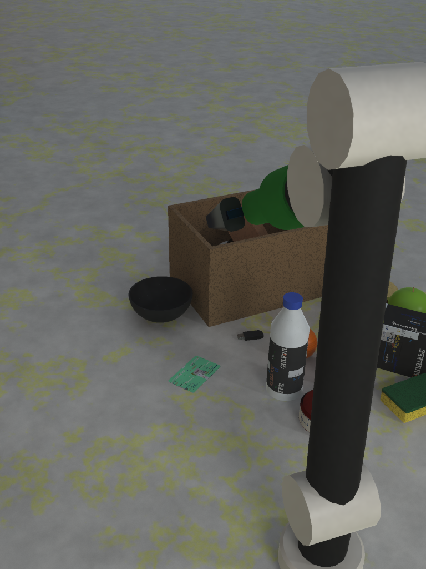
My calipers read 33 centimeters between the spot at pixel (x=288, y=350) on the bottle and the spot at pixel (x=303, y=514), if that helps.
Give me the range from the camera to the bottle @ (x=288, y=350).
101 centimeters
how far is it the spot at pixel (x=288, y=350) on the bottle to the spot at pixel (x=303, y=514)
33 centimeters
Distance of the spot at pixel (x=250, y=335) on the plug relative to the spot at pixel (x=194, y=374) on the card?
15 centimeters
